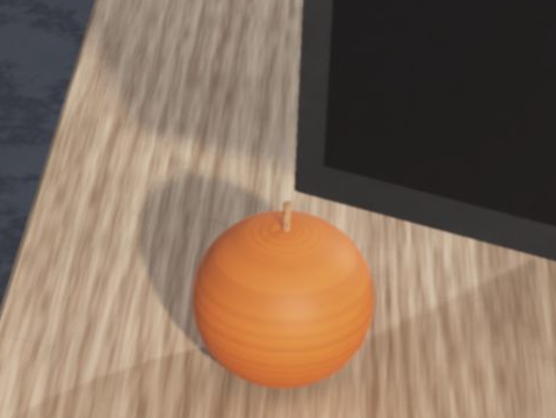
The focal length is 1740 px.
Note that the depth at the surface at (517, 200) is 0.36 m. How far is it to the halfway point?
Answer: 0.18 m
